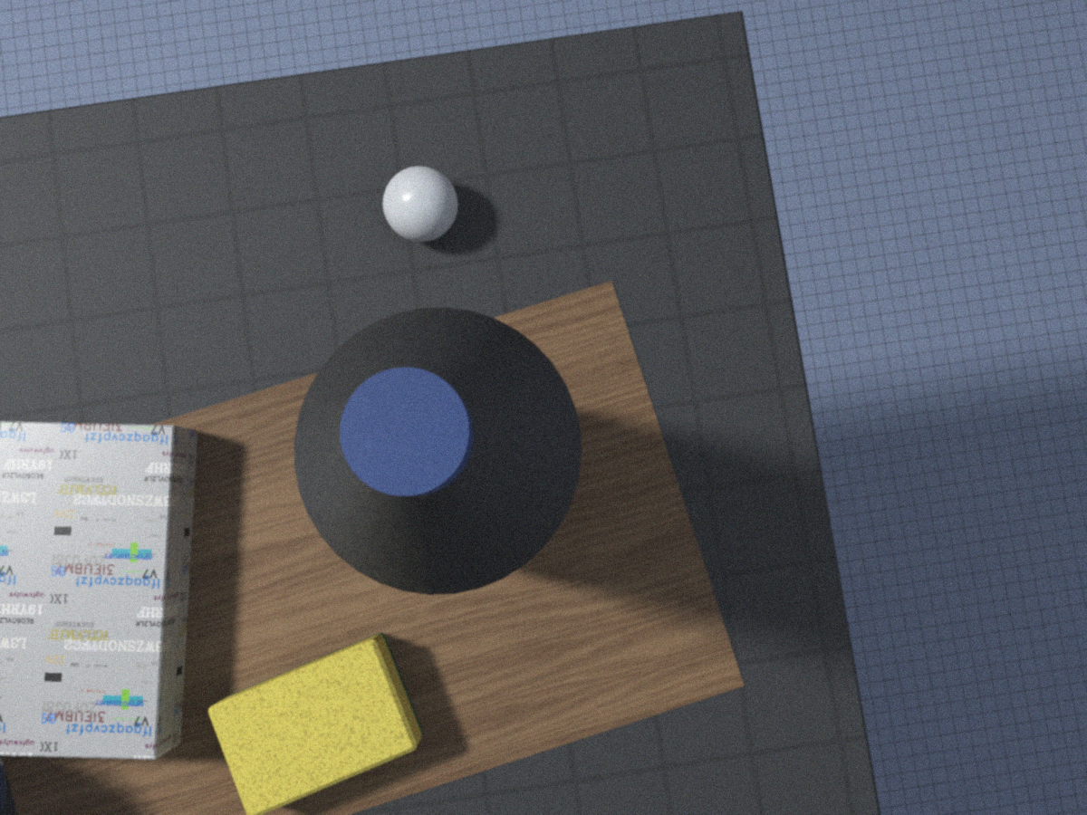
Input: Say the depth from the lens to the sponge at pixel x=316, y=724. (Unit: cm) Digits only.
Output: 51.4
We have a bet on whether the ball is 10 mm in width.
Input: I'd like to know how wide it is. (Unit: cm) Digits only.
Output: 3.7
